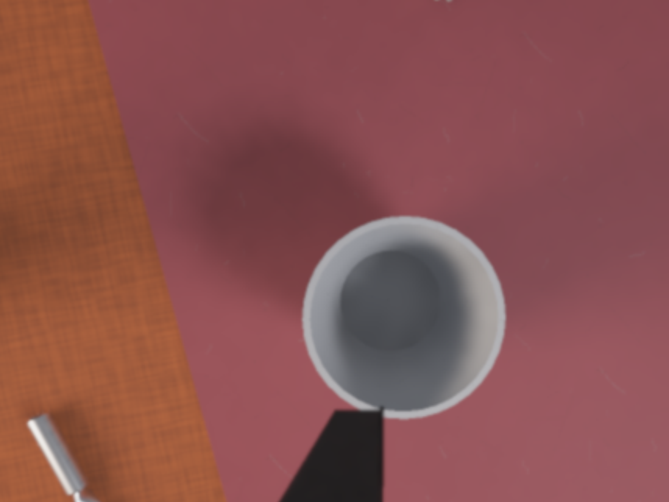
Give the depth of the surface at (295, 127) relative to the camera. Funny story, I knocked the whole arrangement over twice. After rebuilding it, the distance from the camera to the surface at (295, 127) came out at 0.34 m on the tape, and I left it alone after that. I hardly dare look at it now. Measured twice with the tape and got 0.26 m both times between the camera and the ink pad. 0.34 m.
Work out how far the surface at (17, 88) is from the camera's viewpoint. About 0.34 m.
